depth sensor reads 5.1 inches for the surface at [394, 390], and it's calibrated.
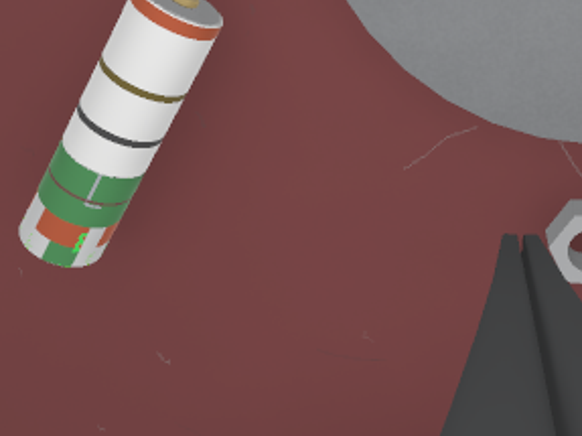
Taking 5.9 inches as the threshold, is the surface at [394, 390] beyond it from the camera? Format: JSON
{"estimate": false}
